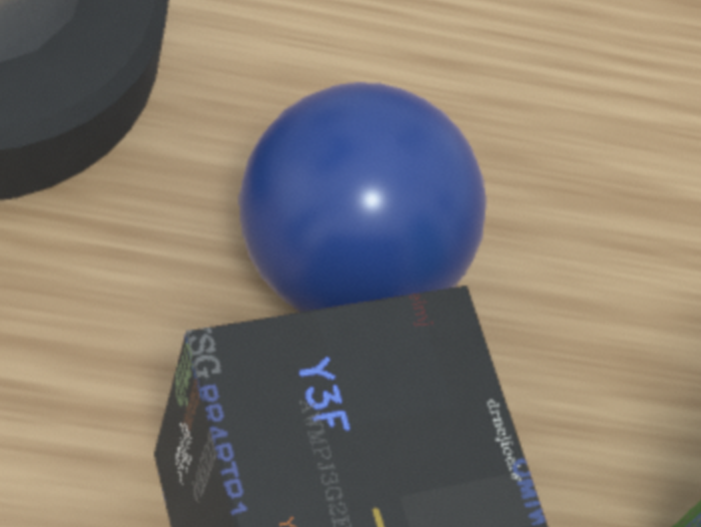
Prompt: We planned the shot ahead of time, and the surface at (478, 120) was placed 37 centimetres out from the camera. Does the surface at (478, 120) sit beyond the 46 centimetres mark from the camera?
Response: No.

